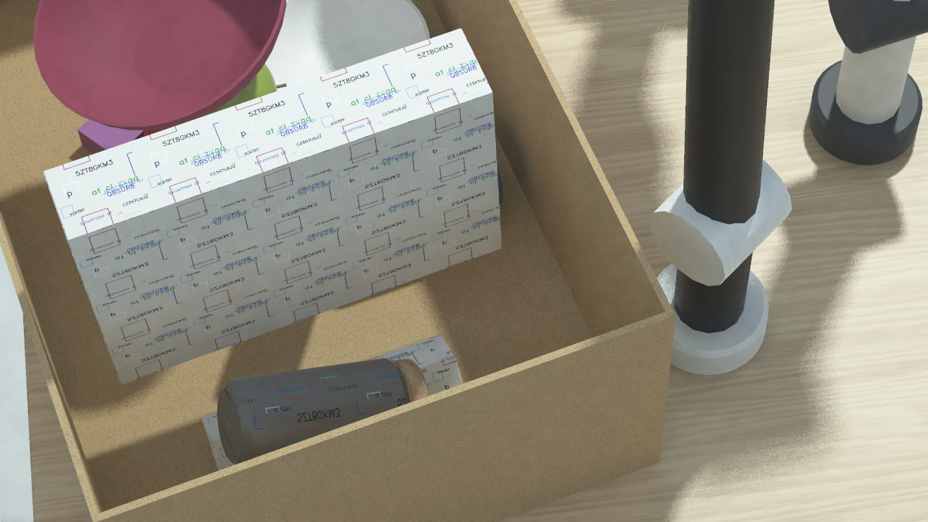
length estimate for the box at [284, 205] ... 0.29 meters
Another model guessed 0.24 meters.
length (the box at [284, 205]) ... 0.29 meters
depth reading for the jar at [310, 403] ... 1.59 meters
